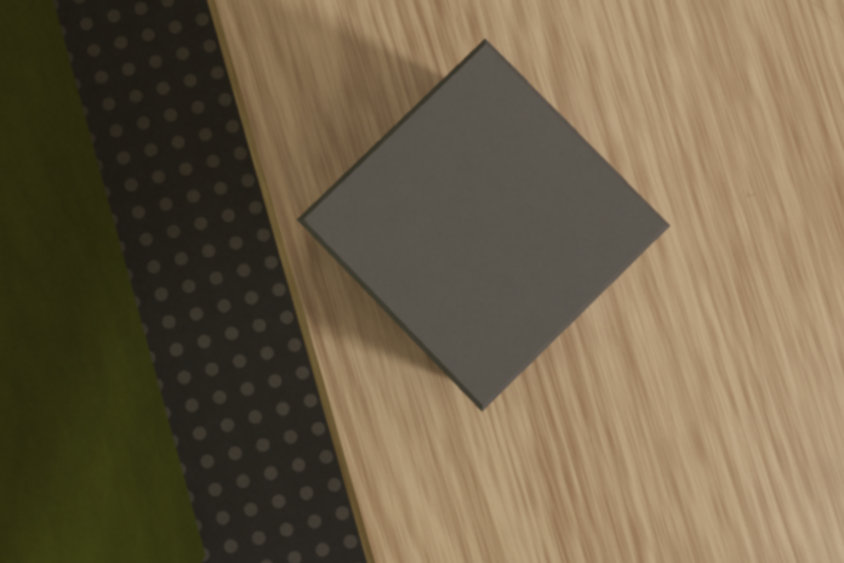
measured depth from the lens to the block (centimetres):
19.1
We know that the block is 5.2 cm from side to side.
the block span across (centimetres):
5.2
